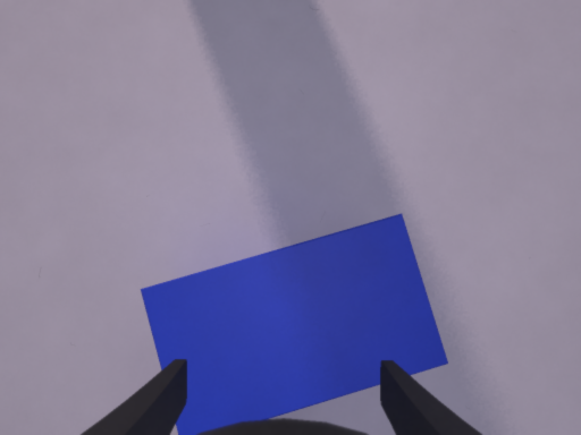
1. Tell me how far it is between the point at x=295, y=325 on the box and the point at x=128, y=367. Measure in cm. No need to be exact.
13 centimetres.
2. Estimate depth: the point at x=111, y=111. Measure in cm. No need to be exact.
29 centimetres.
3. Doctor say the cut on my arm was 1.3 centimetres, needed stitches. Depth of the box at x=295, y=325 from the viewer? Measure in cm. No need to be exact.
21 centimetres.
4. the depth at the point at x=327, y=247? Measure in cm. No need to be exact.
21 centimetres.
